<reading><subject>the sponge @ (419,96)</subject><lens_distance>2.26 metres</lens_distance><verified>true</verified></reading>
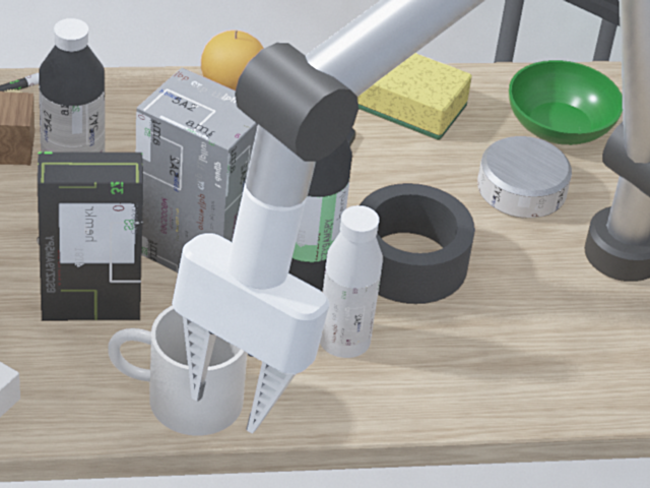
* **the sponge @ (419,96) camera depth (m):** 2.26
